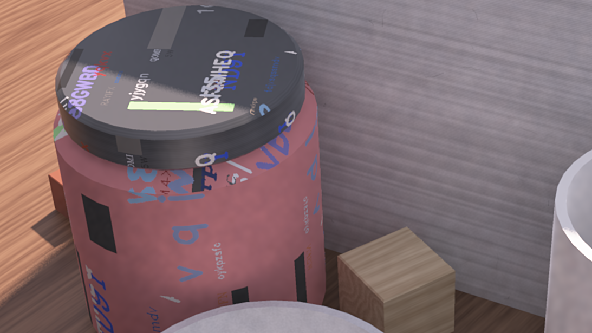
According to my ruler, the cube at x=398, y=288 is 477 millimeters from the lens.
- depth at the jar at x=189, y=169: 436 millimeters
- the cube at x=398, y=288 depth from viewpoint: 477 millimeters
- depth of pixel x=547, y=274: 494 millimeters
